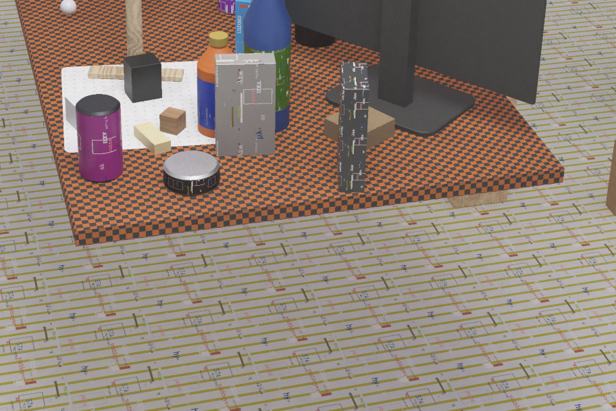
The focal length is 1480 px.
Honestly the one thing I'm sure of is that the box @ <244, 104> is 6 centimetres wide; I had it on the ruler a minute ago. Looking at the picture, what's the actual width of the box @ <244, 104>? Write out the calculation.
Real size = 6.0 cm (as stated)
Answer: 6.0 cm
